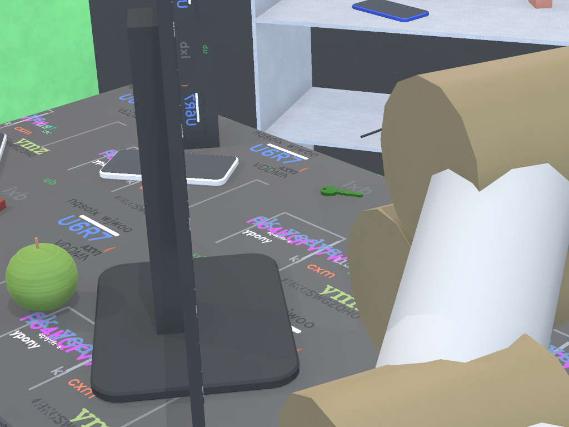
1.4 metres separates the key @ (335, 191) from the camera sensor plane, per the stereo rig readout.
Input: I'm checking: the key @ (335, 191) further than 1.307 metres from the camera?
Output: Yes.
